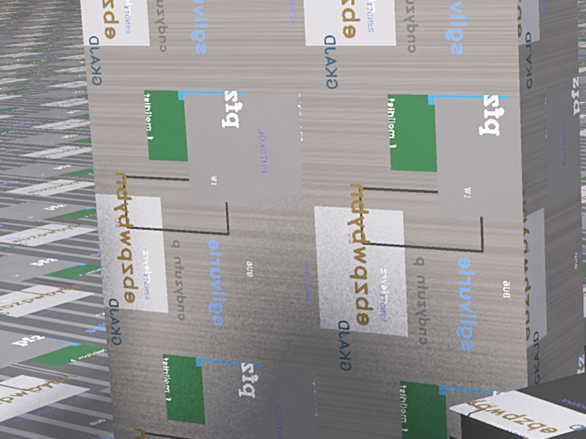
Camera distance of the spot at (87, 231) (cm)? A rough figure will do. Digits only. 132
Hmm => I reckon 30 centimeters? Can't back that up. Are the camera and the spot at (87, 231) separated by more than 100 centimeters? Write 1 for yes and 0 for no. 1
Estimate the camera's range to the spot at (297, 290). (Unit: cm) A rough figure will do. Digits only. 65
